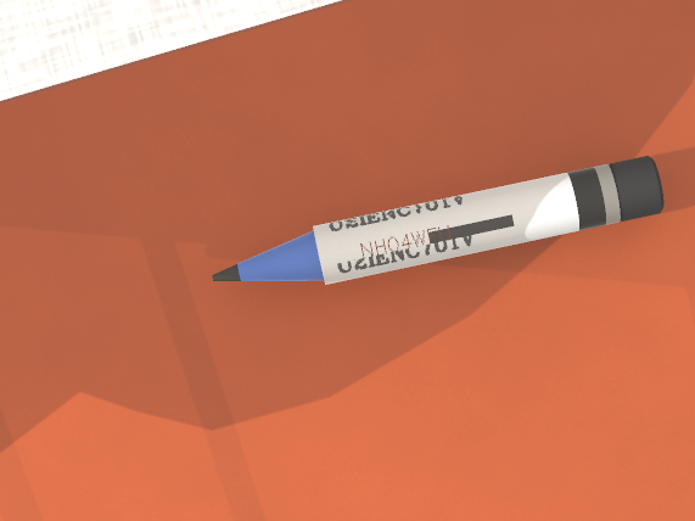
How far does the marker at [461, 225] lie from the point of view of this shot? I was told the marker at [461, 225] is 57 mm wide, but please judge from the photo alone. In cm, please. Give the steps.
Actual span ~ 1.7 cm
Edges: (430, 201), (443, 259)
Span in pixels = sqrt((443 - 430)**2 + (259 - 201)**2) = 59 px
Focal length ~ 2000 px
Depth = focal length * actual span / span in pixels = 2000 * 1.7 / 59 = 57.6 cm
